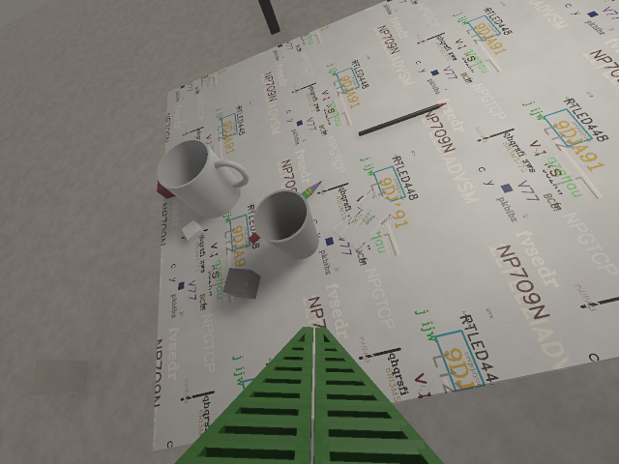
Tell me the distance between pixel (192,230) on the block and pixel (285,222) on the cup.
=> 170 millimetres
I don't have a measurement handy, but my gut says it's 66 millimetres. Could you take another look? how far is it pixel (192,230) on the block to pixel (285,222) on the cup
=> 170 millimetres
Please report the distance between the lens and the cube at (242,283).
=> 398 millimetres
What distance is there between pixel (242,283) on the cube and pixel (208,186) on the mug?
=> 155 millimetres
